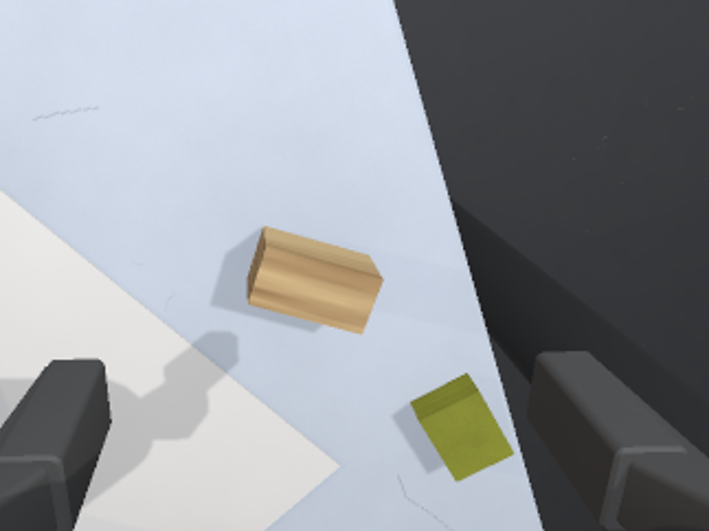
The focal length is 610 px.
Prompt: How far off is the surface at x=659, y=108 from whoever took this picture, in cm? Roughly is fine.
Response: Roughly 99 cm

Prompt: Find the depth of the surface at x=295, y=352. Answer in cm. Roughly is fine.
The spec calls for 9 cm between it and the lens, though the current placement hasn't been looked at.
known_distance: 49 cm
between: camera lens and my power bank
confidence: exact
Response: Roughly 23 cm

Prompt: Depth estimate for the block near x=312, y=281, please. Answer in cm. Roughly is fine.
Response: Roughly 19 cm

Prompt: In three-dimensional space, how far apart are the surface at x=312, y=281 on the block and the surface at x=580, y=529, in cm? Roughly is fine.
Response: Roughly 127 cm

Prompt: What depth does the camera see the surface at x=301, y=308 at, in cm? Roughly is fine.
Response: Roughly 19 cm

